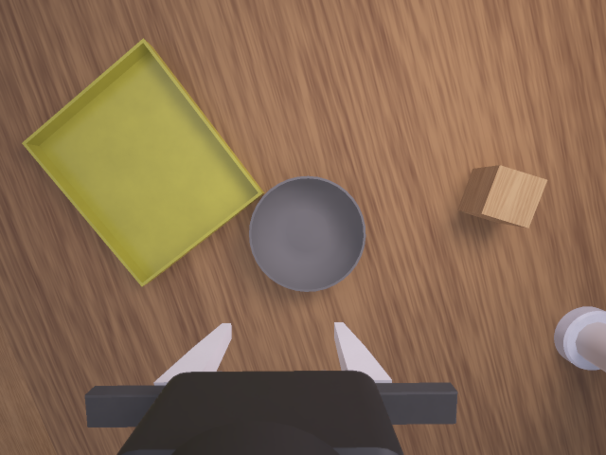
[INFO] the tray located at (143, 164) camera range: 44 centimetres.
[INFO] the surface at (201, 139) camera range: 43 centimetres.
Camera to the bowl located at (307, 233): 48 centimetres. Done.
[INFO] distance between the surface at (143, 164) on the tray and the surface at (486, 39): 54 centimetres.
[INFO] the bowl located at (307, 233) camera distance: 48 centimetres.
